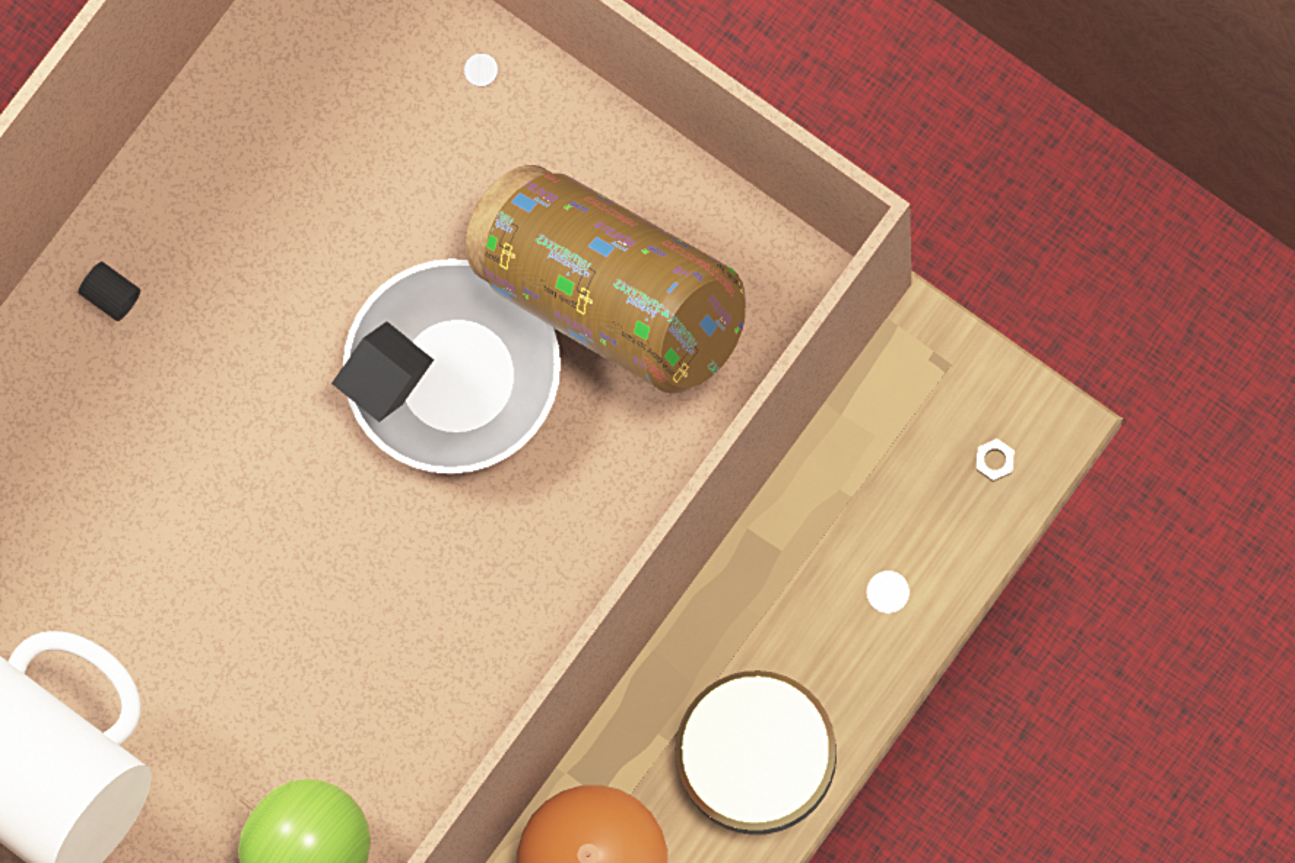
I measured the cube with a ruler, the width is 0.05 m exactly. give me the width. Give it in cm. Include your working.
True size = 5.0 cm (given)
So the width is 5.0 cm.
